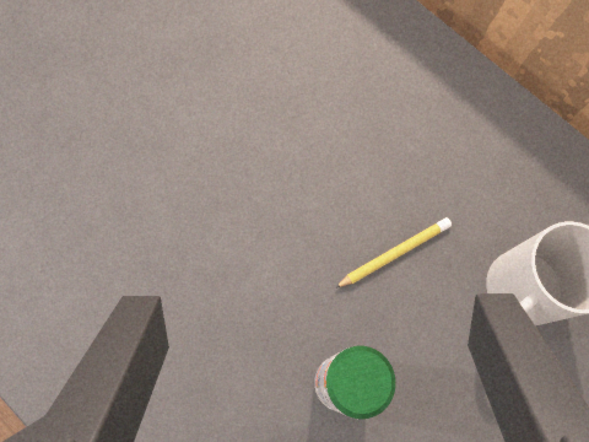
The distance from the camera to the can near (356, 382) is 39 centimetres.
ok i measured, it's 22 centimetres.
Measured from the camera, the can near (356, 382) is 22 centimetres away.
